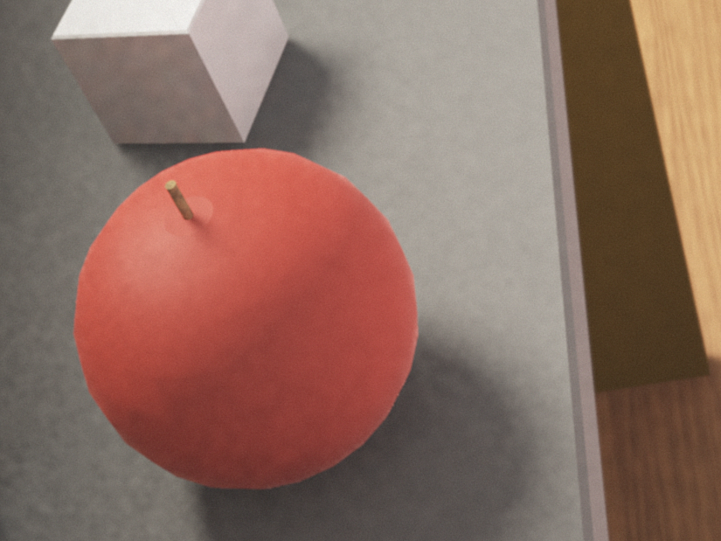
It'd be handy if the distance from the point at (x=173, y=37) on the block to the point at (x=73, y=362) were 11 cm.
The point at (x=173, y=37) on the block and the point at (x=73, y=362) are 9.4 cm apart.
